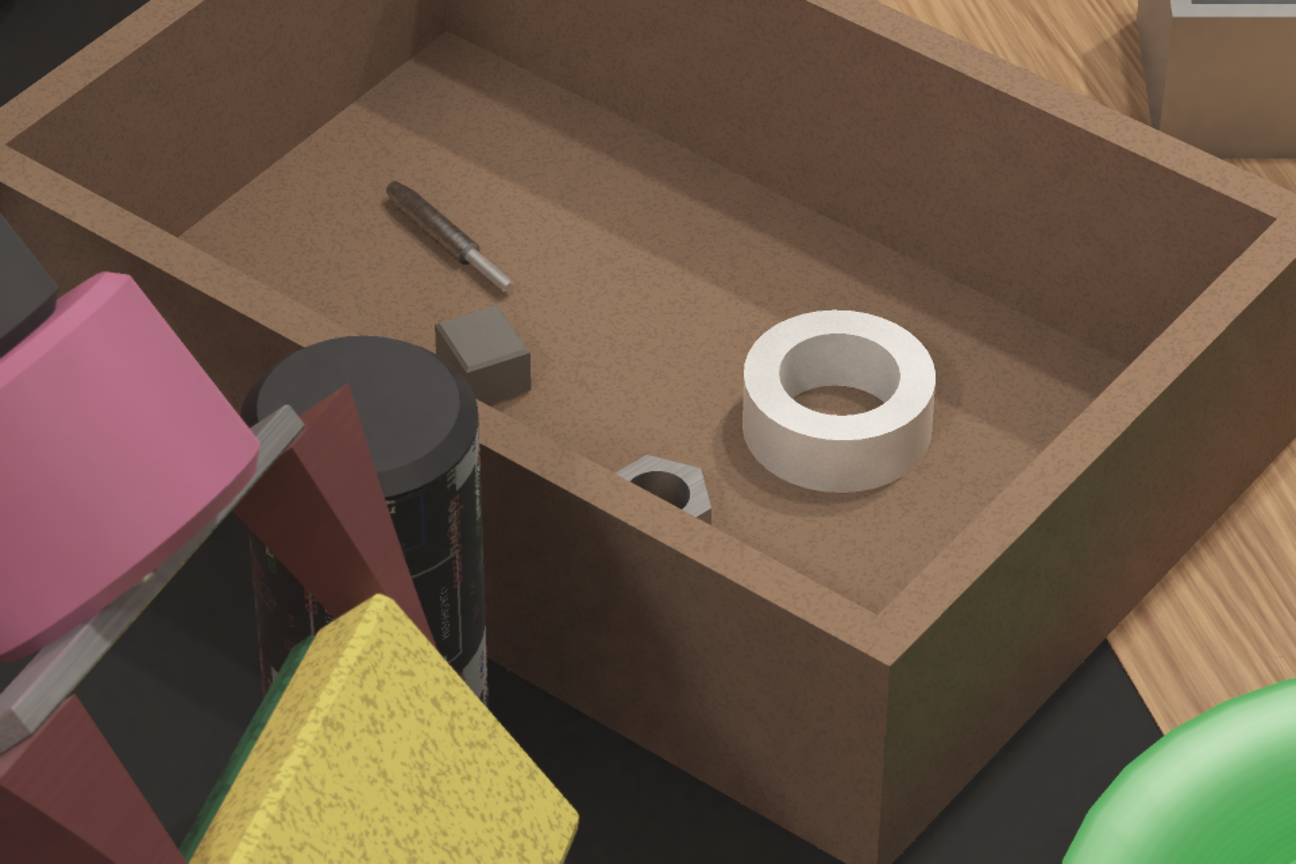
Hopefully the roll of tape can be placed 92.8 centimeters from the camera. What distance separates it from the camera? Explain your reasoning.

Physical span ≈ 5.0 cm
Endpoints: (743, 401), (933, 401)
Span in the image = 933 − 743 = 190 px
Focal length ≈ 4100 px
Depth = focal length × physical span / span in the image = 4100 × 5.0 / 190 = 107.9 cm
